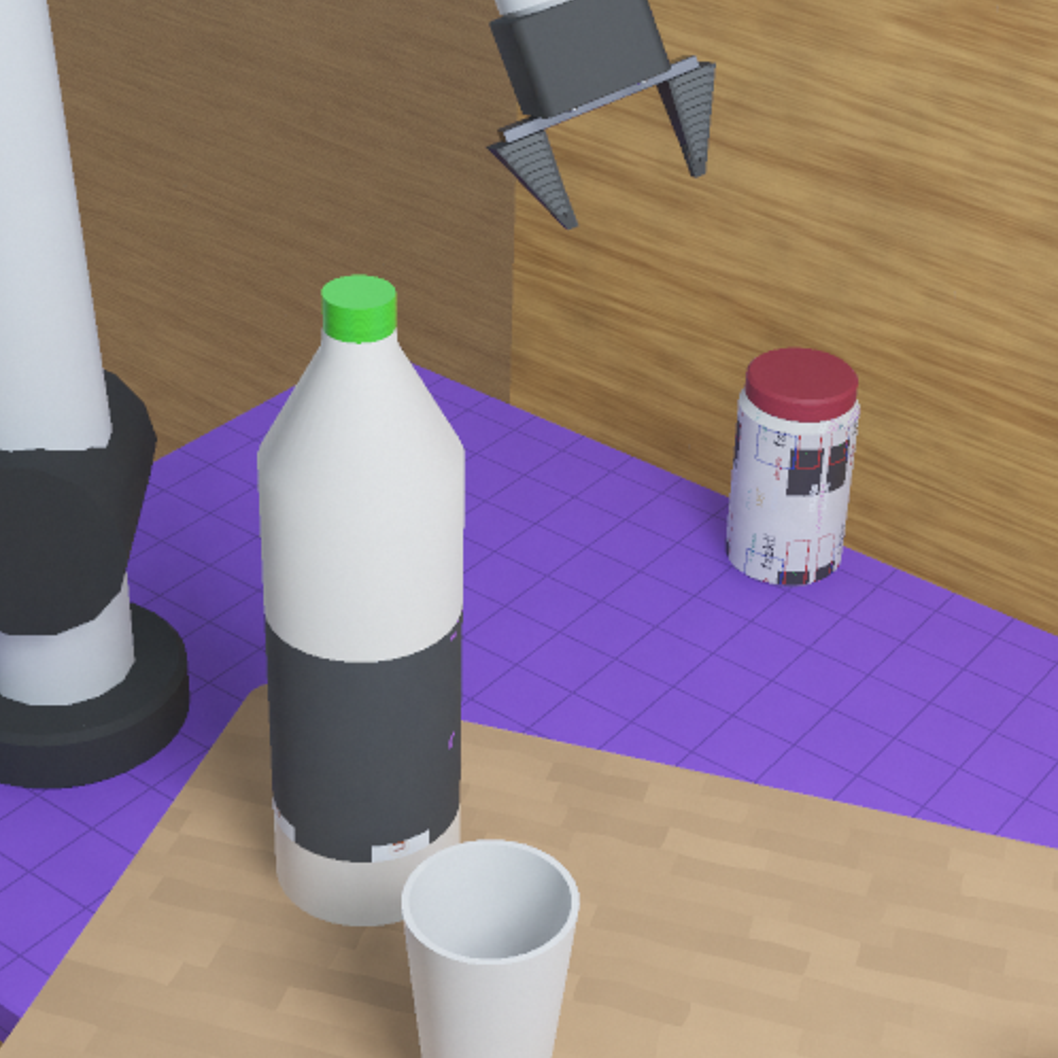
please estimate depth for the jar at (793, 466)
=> 1.201 metres from the camera.
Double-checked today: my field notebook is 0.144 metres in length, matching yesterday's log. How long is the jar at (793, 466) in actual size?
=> Roughly 0.138 metres.
